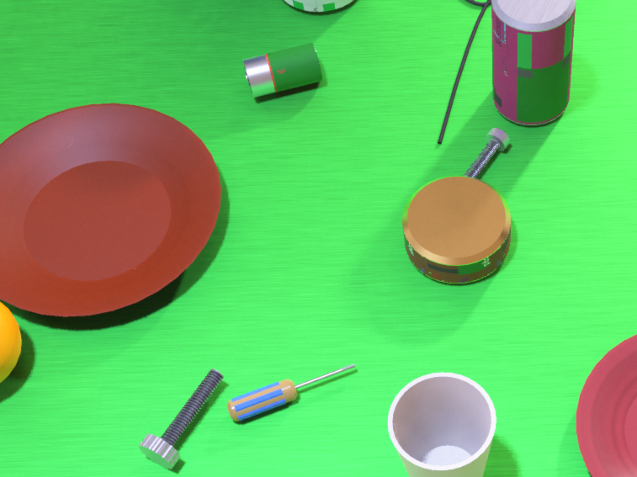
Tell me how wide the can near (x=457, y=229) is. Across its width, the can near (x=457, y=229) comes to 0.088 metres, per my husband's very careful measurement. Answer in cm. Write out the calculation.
Real size = 8.8 cm, as given
So the width is 8.8 cm.
